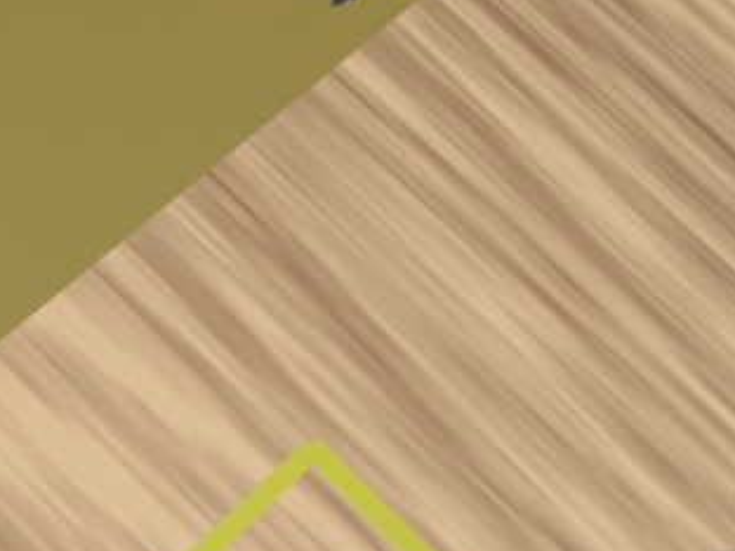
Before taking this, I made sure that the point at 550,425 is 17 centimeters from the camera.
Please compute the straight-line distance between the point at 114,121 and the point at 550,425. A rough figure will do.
10 centimeters
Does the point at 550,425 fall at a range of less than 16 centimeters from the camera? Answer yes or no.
no
